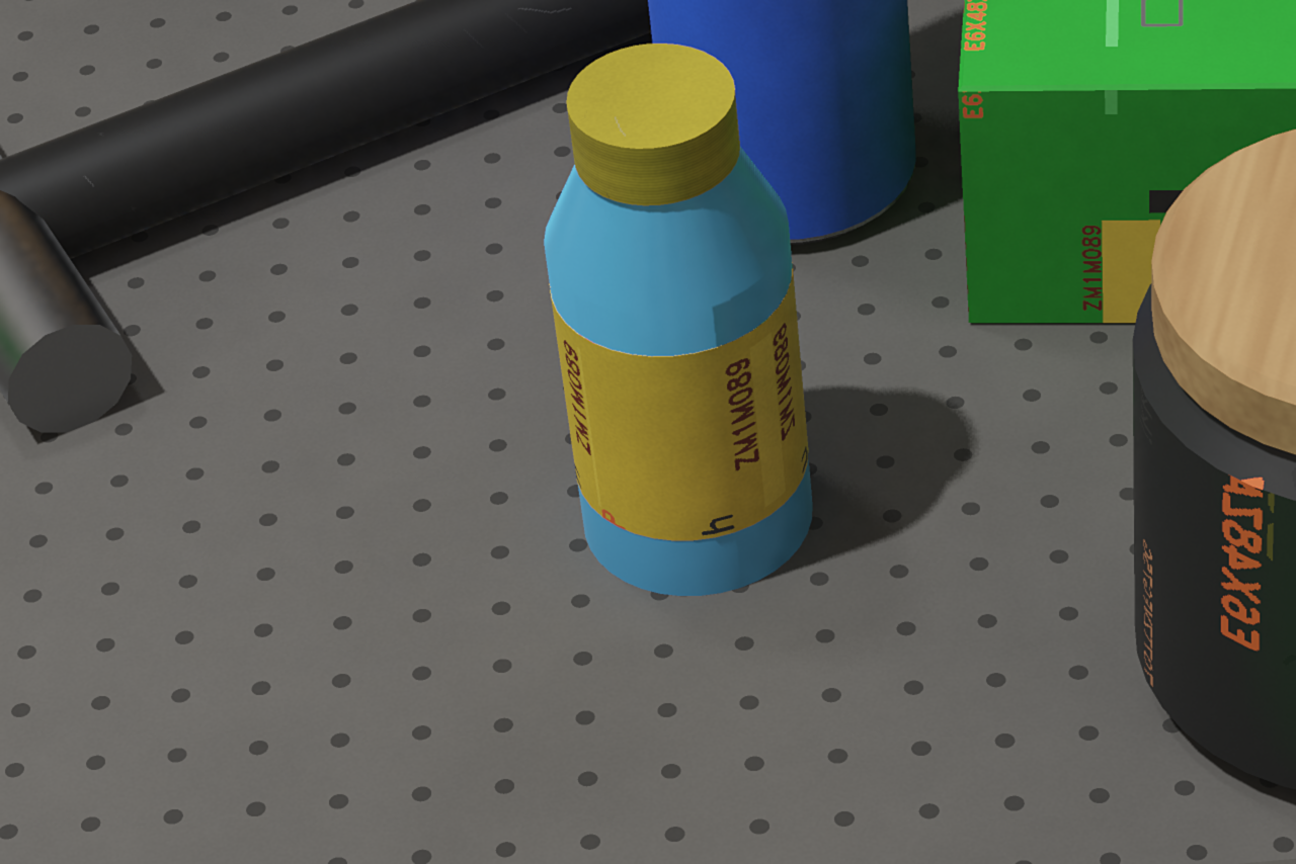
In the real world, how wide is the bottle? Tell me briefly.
Somewhere near 4.4 cm.
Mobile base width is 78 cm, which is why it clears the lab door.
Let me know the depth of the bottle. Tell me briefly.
70.5 cm from the camera.
